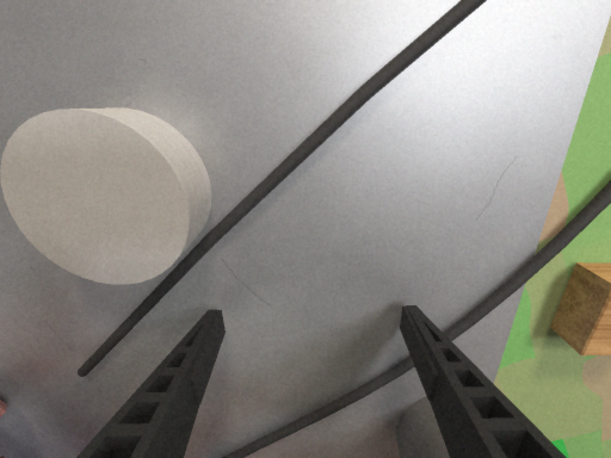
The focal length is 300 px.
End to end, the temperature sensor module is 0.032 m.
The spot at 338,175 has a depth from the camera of 0.1 m.
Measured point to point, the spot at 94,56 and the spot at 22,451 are 0.211 m apart.
